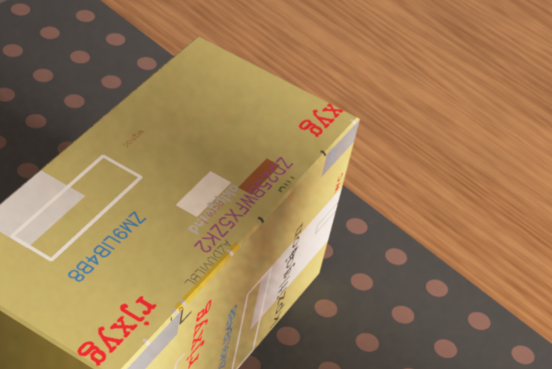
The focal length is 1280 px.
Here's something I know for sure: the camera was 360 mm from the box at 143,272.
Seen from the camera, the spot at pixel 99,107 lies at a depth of 524 mm.
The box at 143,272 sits 360 mm from the camera.
